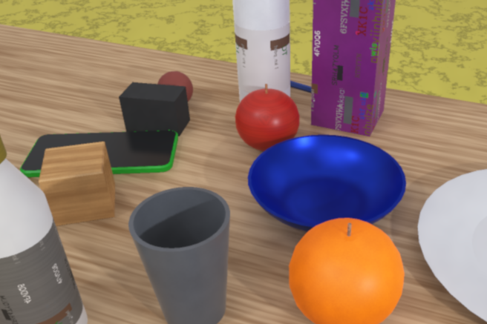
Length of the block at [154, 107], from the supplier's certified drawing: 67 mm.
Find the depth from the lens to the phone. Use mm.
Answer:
527 mm
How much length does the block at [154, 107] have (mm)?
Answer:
67 mm
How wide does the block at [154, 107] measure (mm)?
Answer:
48 mm
